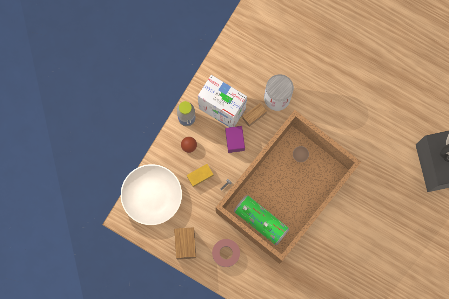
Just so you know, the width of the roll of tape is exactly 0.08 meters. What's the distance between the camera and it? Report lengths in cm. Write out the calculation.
Physical size ≈ 8.0 cm (as stated)
Edge pixels: (212, 252), (239, 252)
Apparent size = 239 − 212 = 27 px
Focal length ≈ 1050 px
Depth = focal length × physical size ÷ apparent size = 1050 × 8.0 ÷ 27 = 311.1 cm
